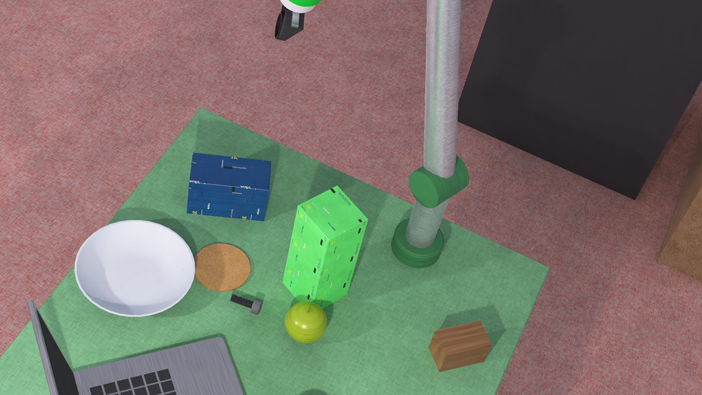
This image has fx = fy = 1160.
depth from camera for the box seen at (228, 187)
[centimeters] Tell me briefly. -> The depth of the box seen at (228, 187) is 177cm.
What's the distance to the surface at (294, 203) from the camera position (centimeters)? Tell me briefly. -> The camera sees the surface at (294, 203) at a depth of 187cm.
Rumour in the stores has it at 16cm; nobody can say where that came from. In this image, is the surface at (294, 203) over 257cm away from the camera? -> Nope
